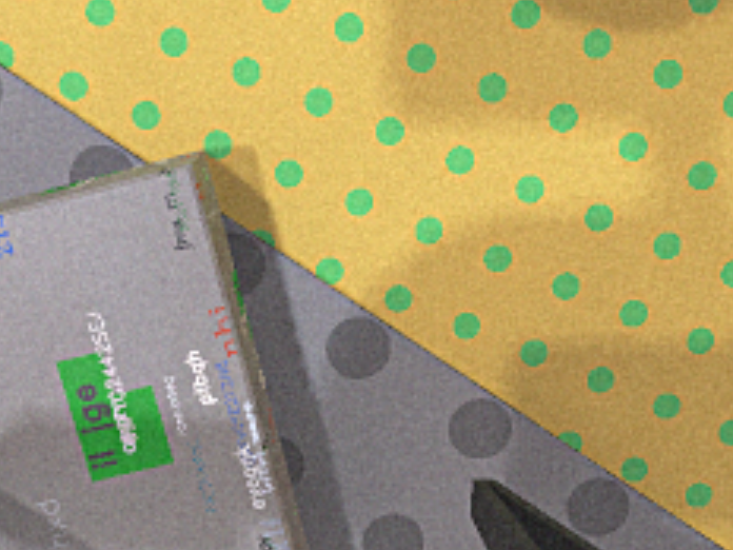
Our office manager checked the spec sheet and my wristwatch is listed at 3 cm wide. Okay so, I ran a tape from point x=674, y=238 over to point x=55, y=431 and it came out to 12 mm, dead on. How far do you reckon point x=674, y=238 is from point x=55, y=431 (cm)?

12 mm can't be right. It looks like about 12.3 cm.

